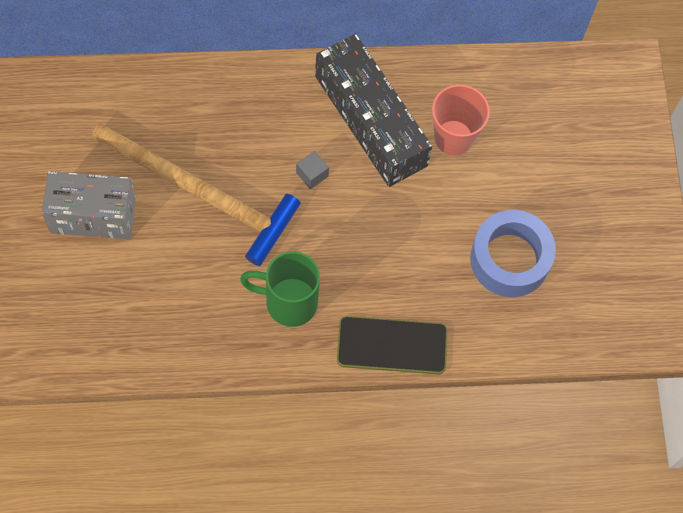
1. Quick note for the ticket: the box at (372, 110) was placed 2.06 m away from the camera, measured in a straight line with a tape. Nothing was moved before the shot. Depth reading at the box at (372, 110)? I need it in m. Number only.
2.06
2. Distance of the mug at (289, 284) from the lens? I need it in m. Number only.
2.03
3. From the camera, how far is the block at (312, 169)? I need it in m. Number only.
2.06
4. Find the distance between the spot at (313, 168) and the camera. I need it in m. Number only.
2.07
